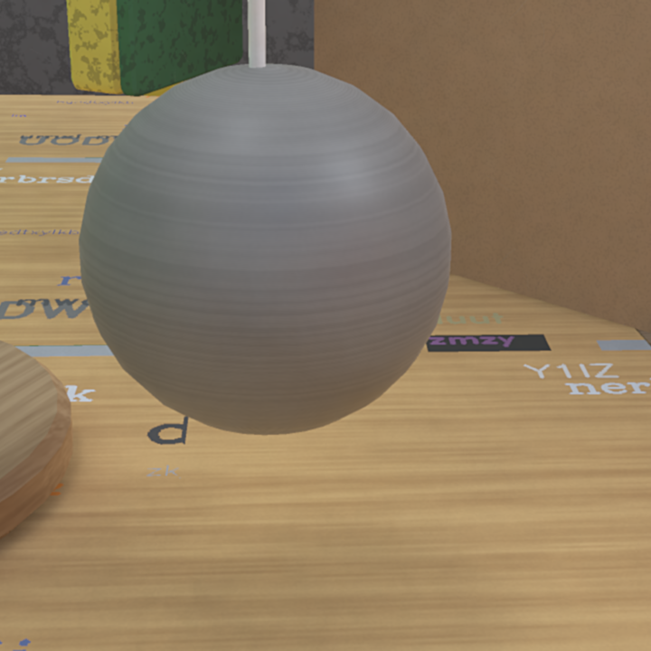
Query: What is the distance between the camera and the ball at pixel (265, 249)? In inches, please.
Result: 8.5 in
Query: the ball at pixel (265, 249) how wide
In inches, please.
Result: 2.5 in
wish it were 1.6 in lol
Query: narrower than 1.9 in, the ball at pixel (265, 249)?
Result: no
